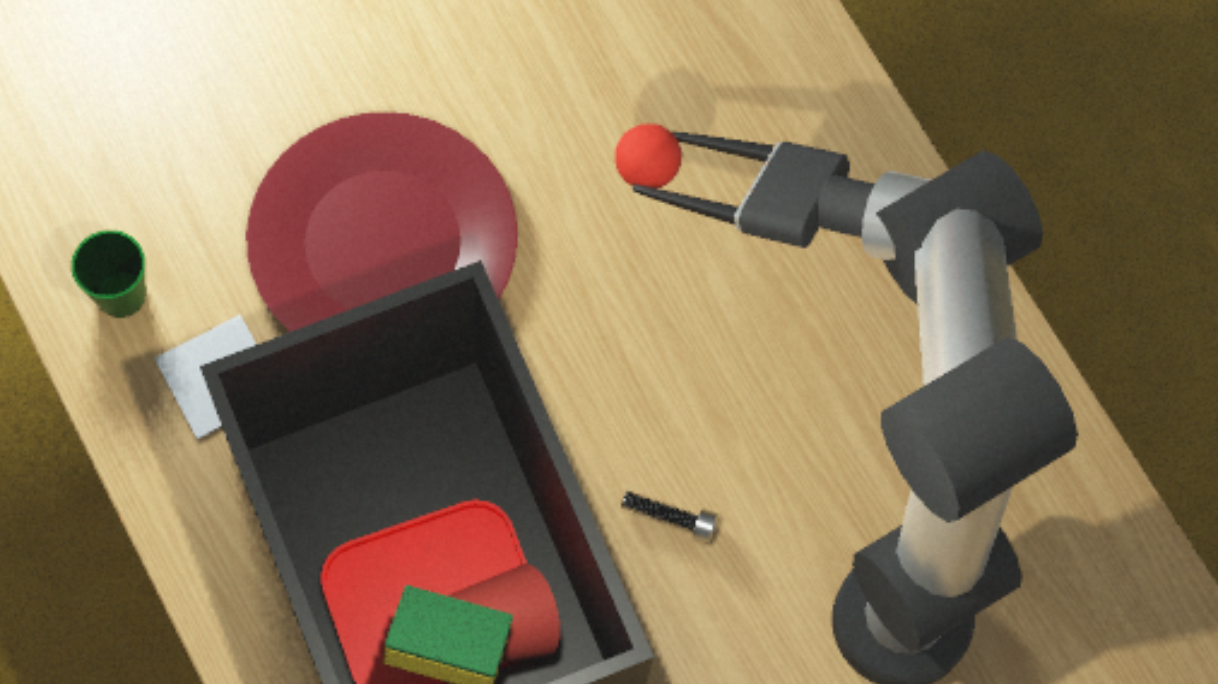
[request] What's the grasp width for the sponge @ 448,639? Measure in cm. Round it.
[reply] 10 cm
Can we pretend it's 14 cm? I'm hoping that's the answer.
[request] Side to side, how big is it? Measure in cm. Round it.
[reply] 10 cm
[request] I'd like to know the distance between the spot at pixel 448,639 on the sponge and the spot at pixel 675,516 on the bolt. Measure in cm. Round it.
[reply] 29 cm
